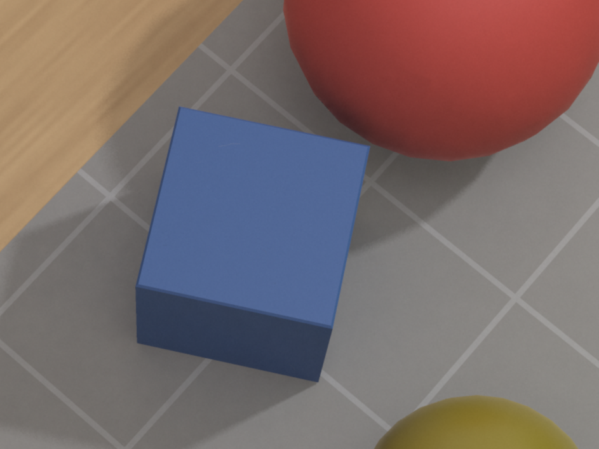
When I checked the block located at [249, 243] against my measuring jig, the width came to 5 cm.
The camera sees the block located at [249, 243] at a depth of 53 cm.
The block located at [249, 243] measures 5 cm across.
